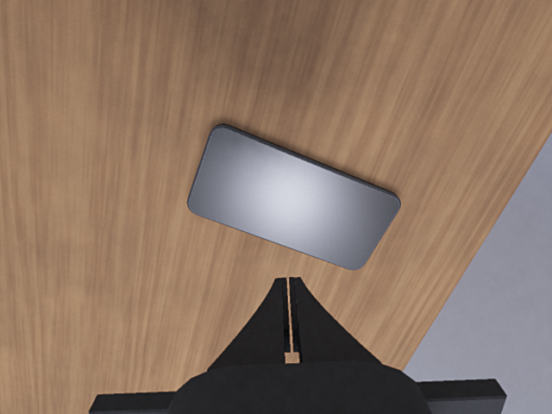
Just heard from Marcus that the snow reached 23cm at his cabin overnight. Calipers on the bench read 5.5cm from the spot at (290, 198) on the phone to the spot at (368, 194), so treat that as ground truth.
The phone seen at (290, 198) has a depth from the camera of 23.8cm.
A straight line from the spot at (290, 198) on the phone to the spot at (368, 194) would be 5.5cm long.
